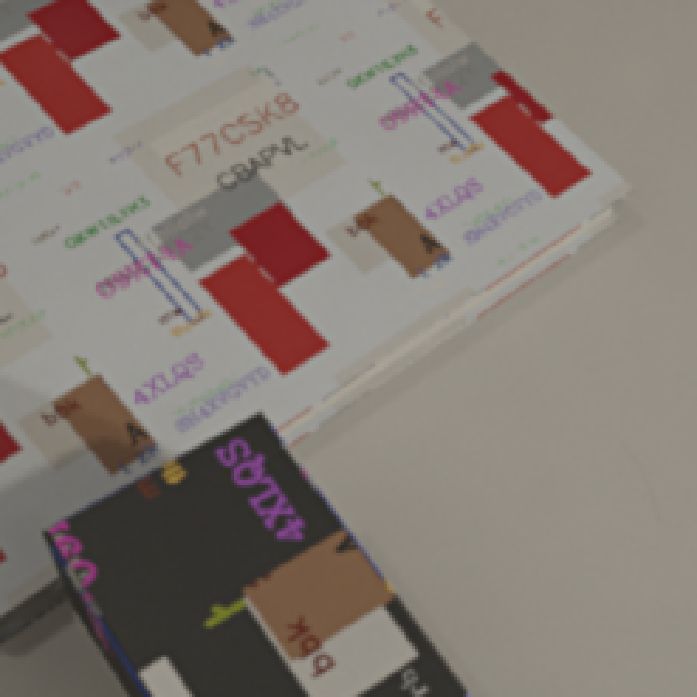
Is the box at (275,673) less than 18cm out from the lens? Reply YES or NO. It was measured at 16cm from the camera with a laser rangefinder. YES
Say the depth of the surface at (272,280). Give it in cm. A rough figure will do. Relative to the camera, the surface at (272,280) sits at a depth of 23cm.
